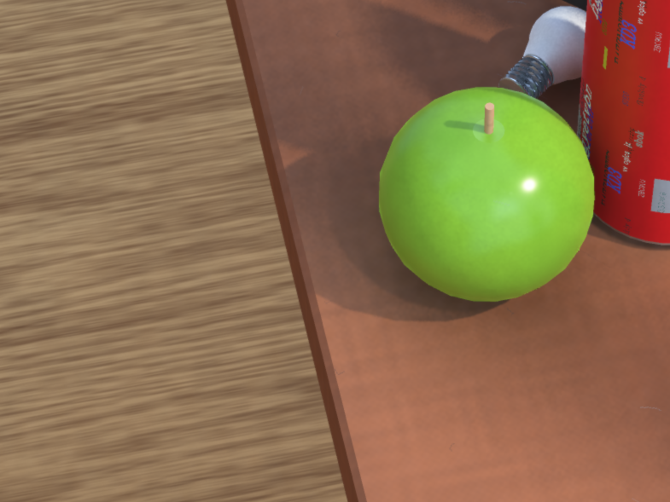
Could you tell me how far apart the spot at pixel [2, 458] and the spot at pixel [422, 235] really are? 94.8 cm
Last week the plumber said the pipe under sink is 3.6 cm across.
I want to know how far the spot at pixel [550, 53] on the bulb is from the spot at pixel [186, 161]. 99.7 cm
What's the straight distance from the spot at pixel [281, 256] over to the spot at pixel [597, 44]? 101.4 cm
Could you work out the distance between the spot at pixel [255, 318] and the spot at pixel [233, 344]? 2.4 cm
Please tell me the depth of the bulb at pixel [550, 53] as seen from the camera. 80.1 cm
